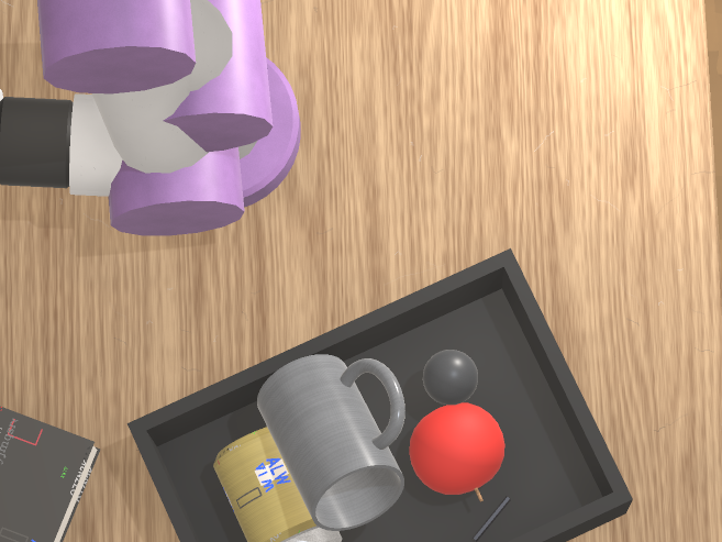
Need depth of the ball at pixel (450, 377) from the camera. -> ~1.9 meters
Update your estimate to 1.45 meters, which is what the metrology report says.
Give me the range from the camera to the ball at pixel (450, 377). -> 1.45 meters
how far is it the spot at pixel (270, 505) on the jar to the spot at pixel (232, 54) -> ~0.25 meters
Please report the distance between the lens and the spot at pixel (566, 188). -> ~1.53 meters
